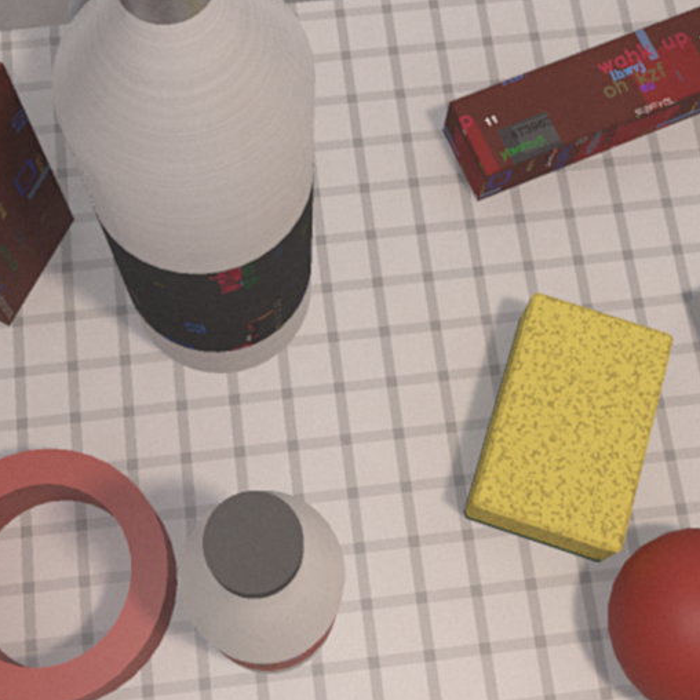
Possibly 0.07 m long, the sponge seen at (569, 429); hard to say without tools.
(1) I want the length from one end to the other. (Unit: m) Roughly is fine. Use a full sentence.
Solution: The overall length of the sponge seen at (569, 429) works out to 0.11 m.
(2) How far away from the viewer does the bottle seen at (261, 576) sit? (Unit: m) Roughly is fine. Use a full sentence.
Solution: In camera coordinates, the bottle seen at (261, 576) has a depth of 0.39 m.
